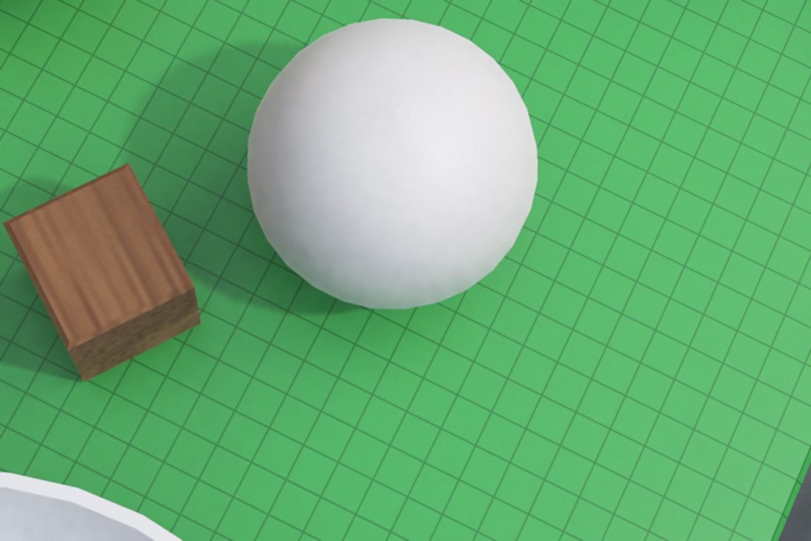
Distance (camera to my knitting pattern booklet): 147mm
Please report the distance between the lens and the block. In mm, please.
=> 372
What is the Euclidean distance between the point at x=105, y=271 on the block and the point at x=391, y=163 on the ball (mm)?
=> 70
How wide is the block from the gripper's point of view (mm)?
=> 31
